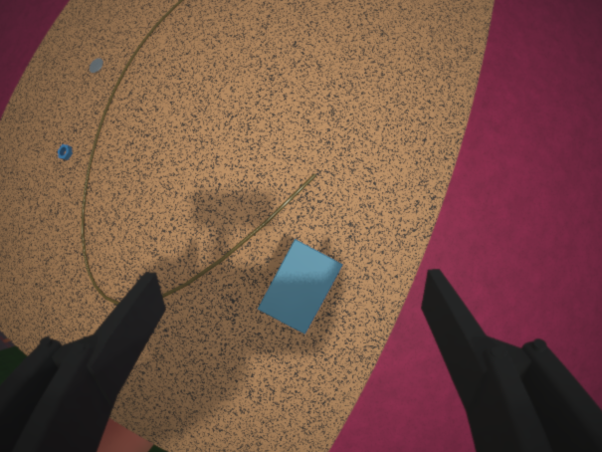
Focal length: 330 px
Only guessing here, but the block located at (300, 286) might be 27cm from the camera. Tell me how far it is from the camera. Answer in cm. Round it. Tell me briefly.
Roughly 24cm.
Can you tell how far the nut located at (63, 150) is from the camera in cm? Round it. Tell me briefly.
Around 31cm.
